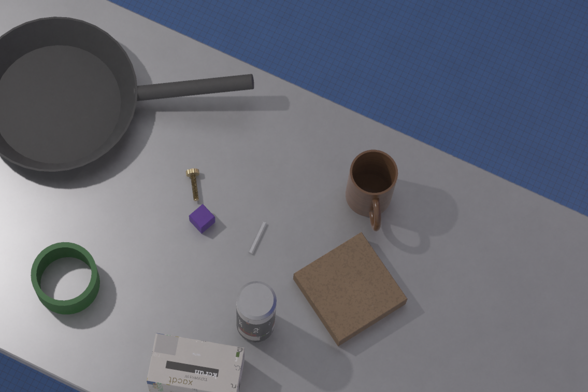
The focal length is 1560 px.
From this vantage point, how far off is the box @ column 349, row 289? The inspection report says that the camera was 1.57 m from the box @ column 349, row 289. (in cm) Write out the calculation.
Distance from the camera = 157.0 cm (your figure)
There's nothing to calculate: the depth is 157.0 cm.
